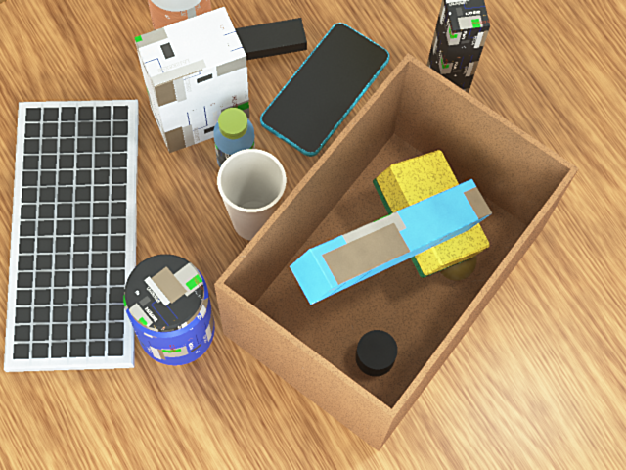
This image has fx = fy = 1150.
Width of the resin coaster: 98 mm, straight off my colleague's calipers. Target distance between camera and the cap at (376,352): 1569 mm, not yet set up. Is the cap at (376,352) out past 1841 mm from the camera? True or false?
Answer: false
